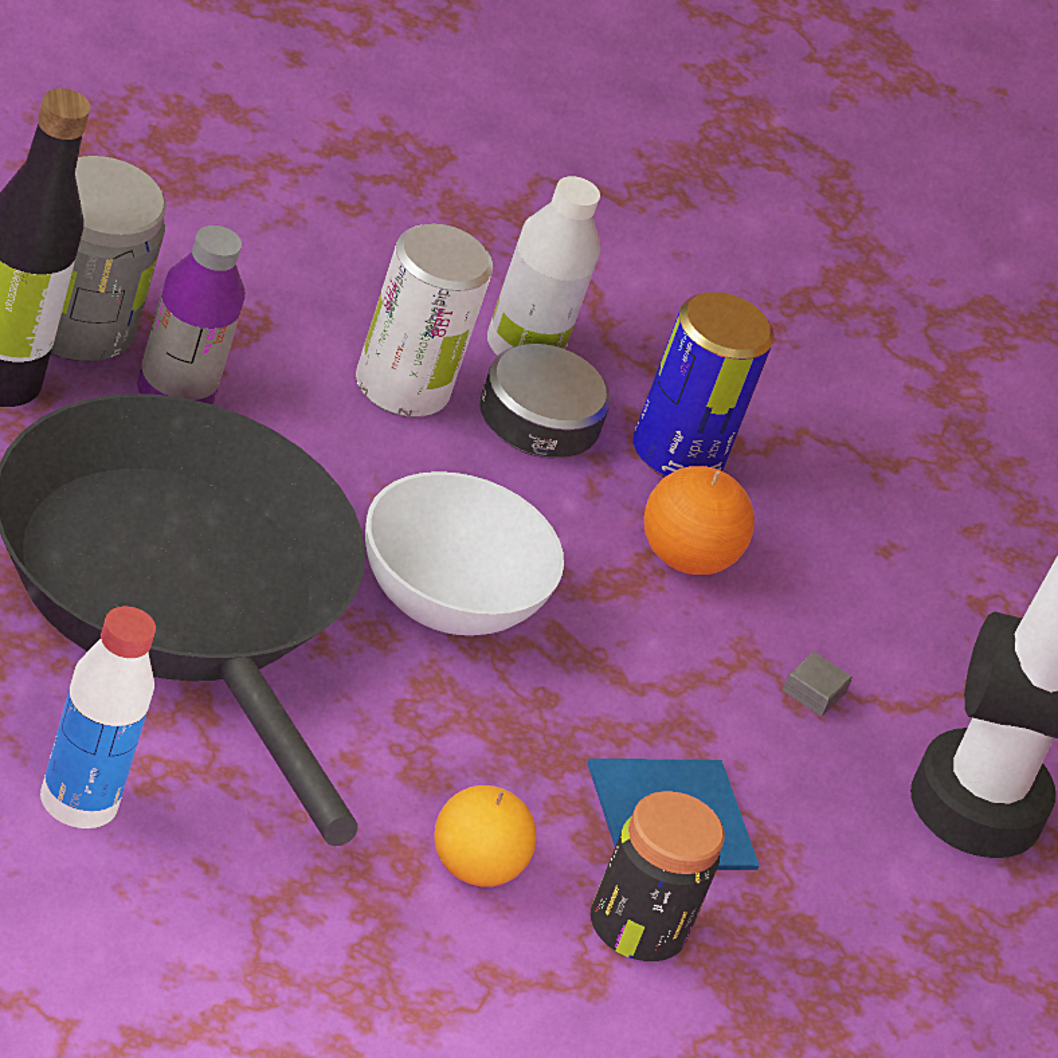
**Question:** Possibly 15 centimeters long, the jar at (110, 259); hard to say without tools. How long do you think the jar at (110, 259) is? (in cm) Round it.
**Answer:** It's about 13 centimeters long.

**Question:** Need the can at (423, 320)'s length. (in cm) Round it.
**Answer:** Roughly 13 centimeters.

